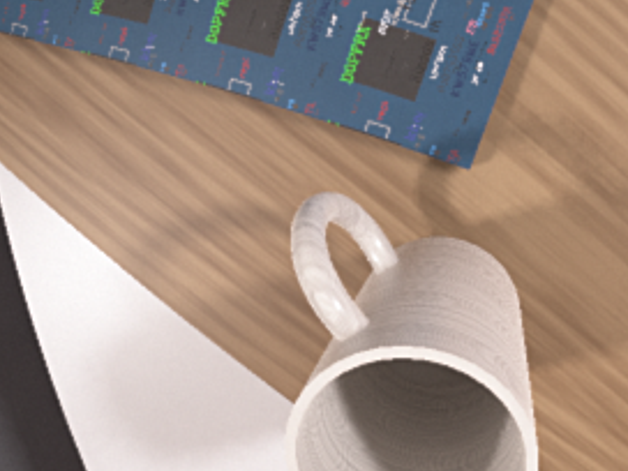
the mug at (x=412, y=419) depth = 0.244 m
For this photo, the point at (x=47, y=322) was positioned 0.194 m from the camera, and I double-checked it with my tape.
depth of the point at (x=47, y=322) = 0.194 m
